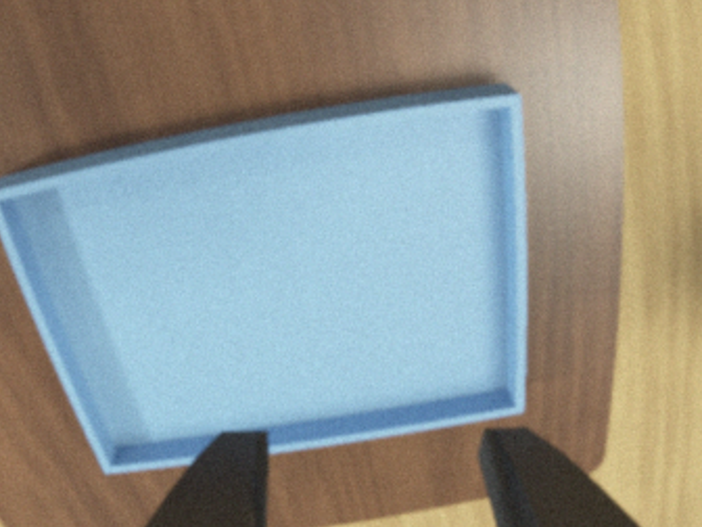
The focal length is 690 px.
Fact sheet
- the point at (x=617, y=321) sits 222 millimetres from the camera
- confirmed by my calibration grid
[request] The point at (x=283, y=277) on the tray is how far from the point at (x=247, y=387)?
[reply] I get 43 millimetres.
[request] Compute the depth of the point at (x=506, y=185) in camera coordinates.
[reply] That's 190 millimetres.
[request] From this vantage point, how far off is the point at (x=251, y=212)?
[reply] 190 millimetres.
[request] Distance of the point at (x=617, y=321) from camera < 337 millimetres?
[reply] Yes.
